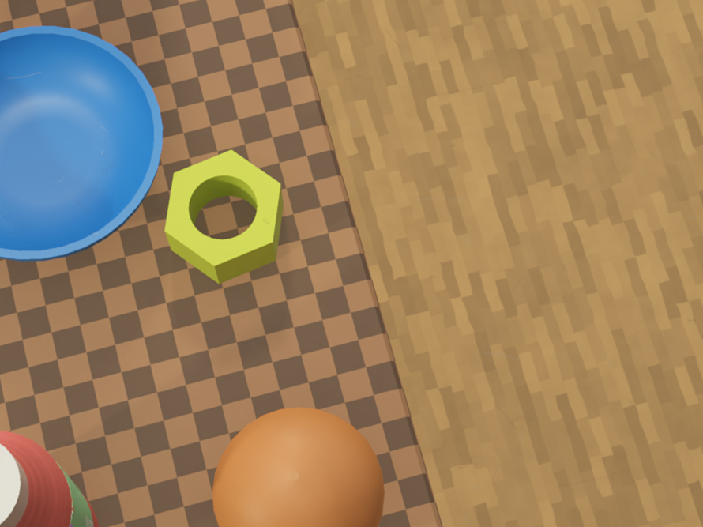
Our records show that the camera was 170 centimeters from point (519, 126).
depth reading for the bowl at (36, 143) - 79.3 centimeters
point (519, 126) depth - 170 centimeters
